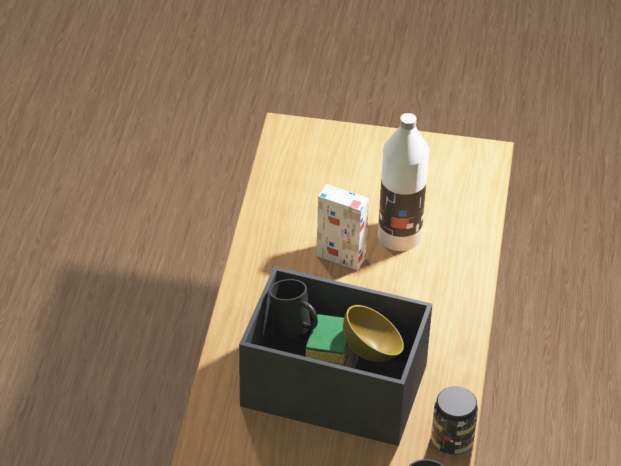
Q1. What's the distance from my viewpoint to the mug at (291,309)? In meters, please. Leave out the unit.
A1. 3.26

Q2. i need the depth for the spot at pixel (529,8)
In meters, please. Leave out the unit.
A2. 5.42

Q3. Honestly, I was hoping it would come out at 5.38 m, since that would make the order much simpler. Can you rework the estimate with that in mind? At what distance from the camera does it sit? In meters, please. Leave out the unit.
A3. 5.42

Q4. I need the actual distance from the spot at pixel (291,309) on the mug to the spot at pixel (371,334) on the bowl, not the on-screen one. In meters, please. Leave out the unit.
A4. 0.16

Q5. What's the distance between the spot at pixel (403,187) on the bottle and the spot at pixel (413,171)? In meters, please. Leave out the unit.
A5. 0.04

